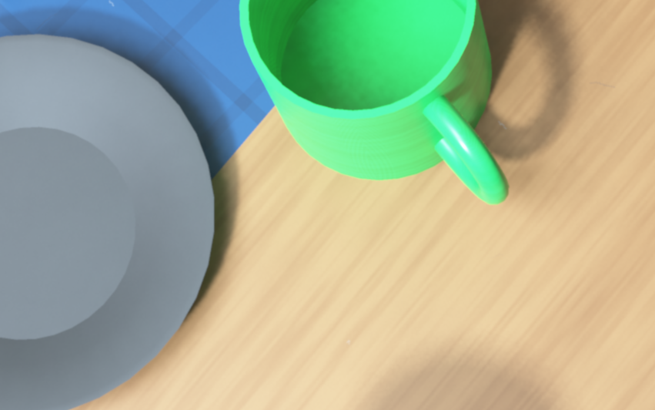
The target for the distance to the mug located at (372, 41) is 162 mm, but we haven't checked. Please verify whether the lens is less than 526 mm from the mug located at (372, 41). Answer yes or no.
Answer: no
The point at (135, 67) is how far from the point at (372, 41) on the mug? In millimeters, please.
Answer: approximately 91 mm
